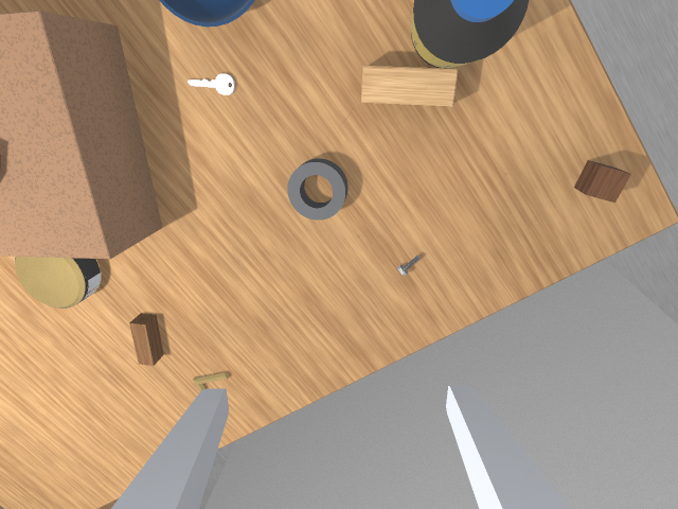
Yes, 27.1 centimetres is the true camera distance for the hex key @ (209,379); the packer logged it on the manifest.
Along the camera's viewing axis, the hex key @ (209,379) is 27.1 centimetres out.
